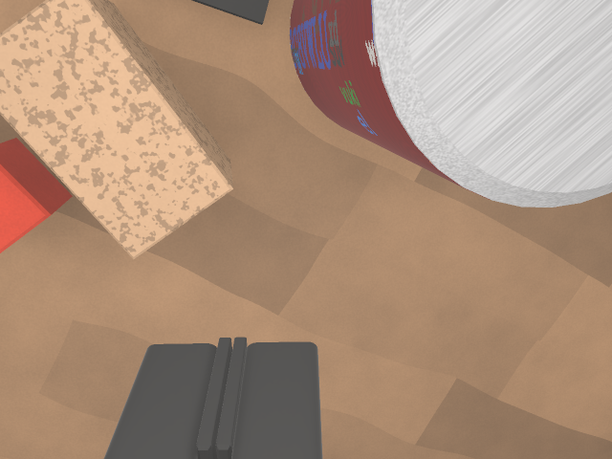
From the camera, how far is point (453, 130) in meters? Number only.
0.08

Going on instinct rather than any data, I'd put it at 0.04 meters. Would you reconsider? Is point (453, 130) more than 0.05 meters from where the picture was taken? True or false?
true

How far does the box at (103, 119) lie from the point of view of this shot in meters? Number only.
0.13

